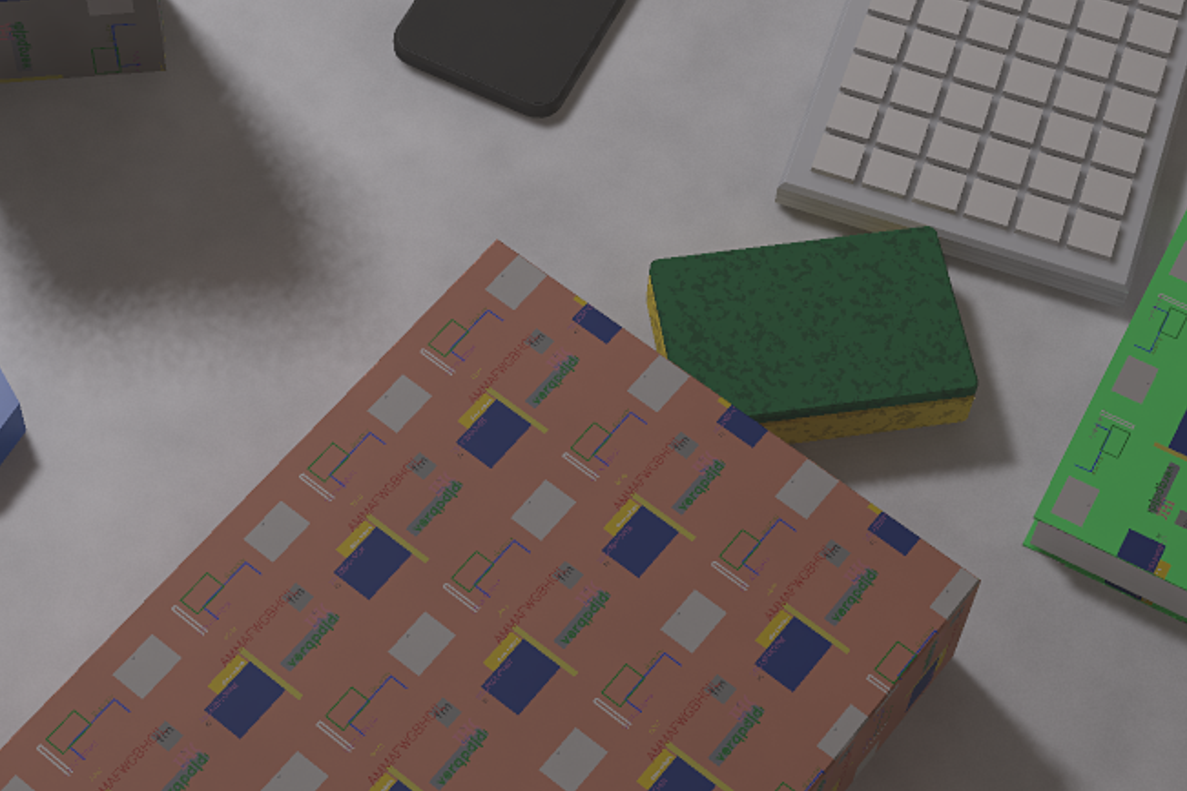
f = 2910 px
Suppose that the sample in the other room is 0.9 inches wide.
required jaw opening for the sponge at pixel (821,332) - 2.8 inches
